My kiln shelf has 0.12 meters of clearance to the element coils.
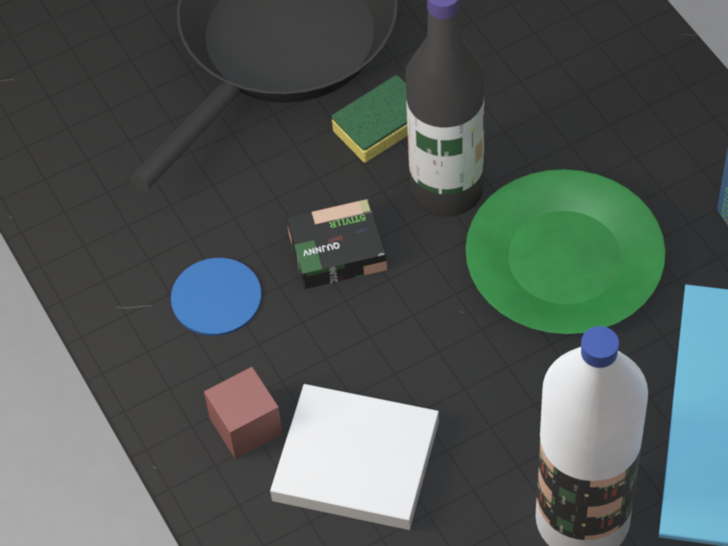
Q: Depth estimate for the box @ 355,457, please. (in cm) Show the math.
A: Physical span ~ 13.6 cm
Opposite edges: (286, 441), (425, 470)
Apparent span = sqrt((425 - 286)**2 + (470 - 441)**2) = 142 px
Focal length ~ 2040 px
Distance from the camera = focal length * physical span / apparent span = 2040 * 13.6 / 142 = 195.4 cm
